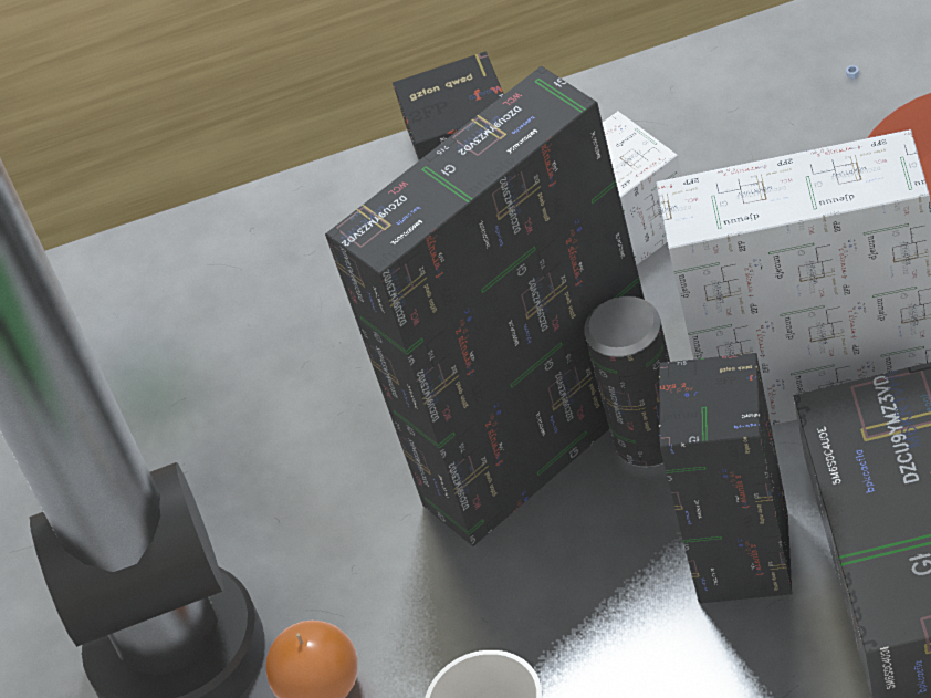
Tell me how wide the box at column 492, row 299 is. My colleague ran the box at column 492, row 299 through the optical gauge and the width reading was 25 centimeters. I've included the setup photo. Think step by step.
Physical size = 25.0 cm, as given
So the width is 25.0 cm.
